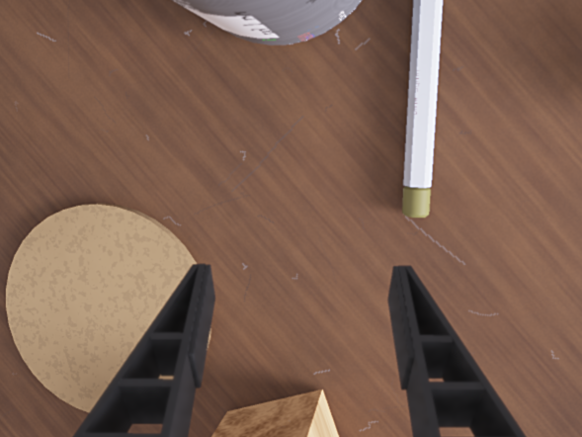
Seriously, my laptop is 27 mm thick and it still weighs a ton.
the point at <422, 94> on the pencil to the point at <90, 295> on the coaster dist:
151 mm.
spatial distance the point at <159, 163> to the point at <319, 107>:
66 mm.
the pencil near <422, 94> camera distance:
177 mm.
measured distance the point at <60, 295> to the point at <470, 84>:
179 mm.
